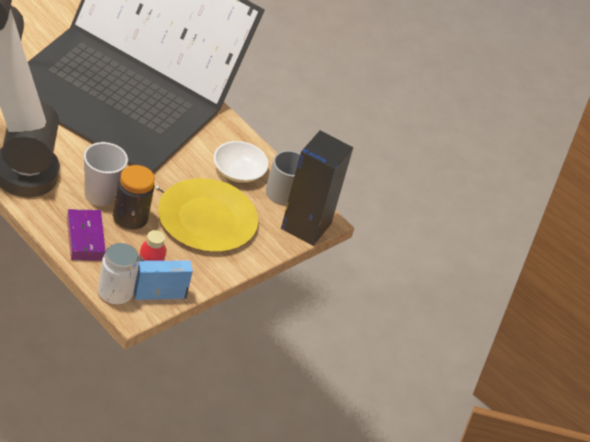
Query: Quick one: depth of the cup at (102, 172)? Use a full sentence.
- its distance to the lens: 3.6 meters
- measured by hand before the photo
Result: The camera sees the cup at (102, 172) at a depth of 3.6 meters.
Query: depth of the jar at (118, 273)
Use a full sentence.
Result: The jar at (118, 273) sits 3.46 meters from the camera.
